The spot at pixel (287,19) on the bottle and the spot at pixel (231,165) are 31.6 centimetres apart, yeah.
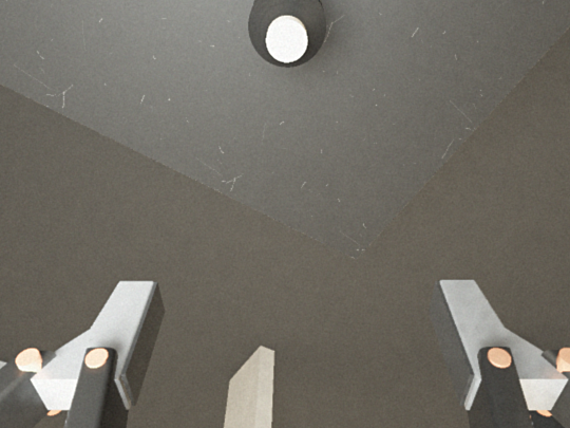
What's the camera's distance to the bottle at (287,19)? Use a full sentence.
The bottle at (287,19) is at a depth of 42 centimetres.
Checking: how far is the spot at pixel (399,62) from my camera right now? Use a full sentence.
In camera coordinates, the spot at pixel (399,62) has a depth of 61.2 centimetres.
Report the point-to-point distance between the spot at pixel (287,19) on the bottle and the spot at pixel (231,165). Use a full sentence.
The spot at pixel (287,19) on the bottle and the spot at pixel (231,165) are 31.6 centimetres apart.
